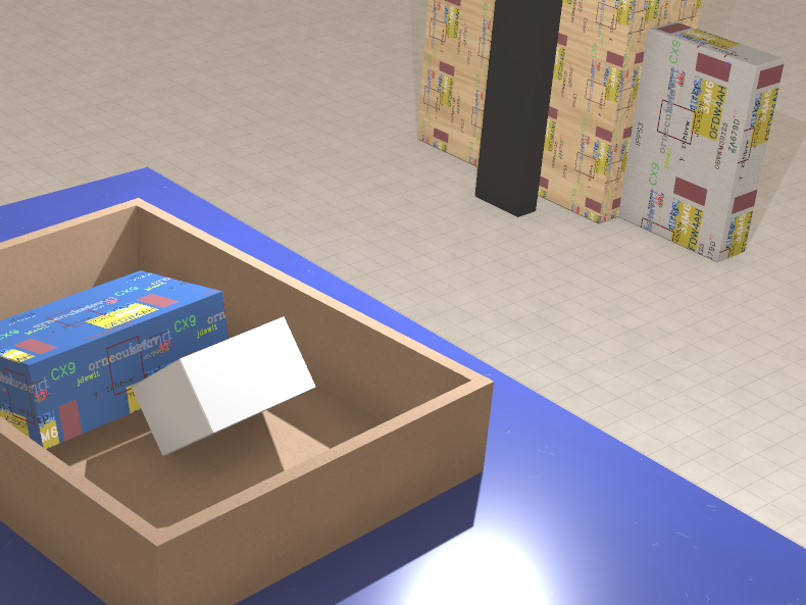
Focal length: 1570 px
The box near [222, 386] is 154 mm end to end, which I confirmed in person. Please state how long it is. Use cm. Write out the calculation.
Actual span ≈ 15.4 cm (your figure)
There's nothing to calculate: the length is 15.4 cm.
